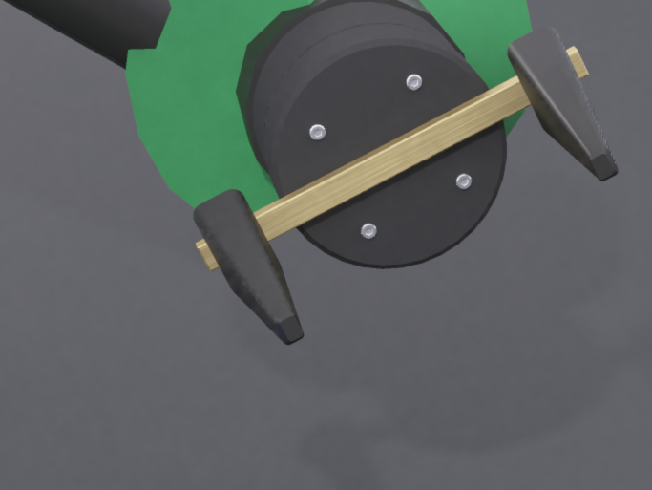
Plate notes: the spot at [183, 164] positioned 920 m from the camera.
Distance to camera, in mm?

Roughly 925 millimetres. The 920 m figure must have the wrong number or unit.

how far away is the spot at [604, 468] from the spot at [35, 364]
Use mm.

I get 301 millimetres.

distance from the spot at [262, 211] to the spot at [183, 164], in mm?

Around 121 millimetres.

